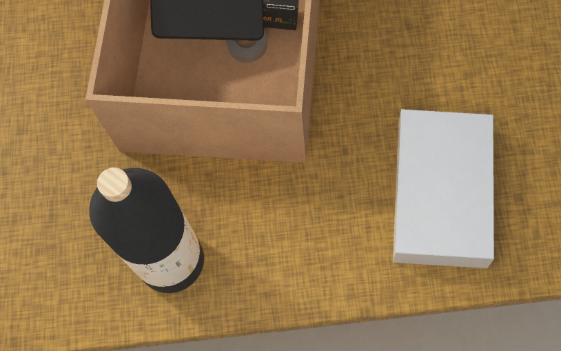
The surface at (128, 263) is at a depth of 97 cm.
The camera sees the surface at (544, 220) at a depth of 111 cm.
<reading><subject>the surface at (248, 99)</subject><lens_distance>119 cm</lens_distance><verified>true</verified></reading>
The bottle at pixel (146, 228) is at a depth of 88 cm.
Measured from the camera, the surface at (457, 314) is 170 cm away.
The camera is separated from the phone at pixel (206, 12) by 114 cm.
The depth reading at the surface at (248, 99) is 119 cm.
